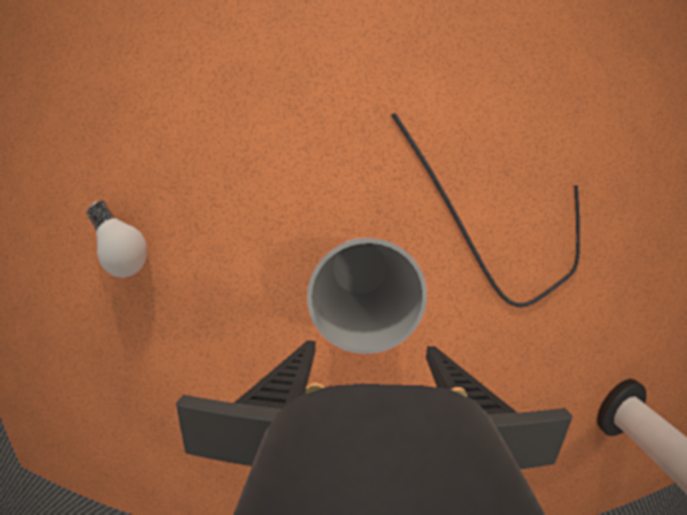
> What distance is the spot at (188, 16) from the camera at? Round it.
Roughly 30 cm.
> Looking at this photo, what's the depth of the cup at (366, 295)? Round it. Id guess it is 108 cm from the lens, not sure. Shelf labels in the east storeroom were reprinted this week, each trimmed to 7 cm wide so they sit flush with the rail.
Roughly 34 cm.
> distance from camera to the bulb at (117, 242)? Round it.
Roughly 29 cm.
